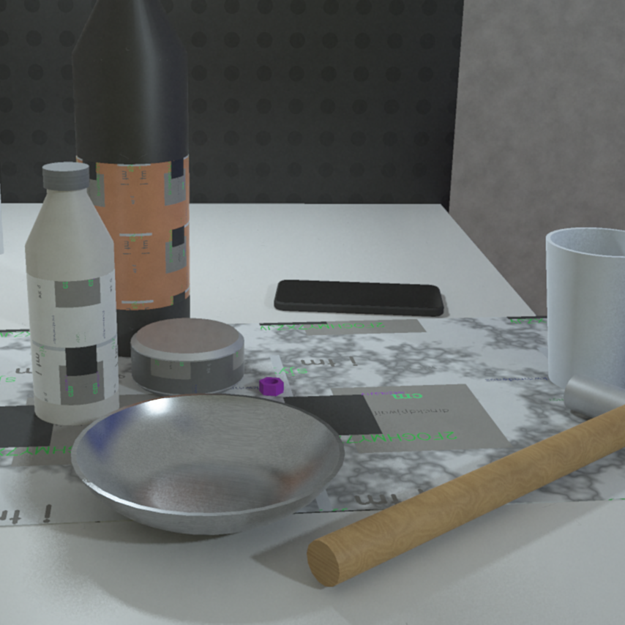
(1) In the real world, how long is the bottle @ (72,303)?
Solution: 0.177 meters
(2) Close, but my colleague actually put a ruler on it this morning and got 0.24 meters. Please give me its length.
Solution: 0.24 meters
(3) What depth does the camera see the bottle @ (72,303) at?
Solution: 0.947 meters
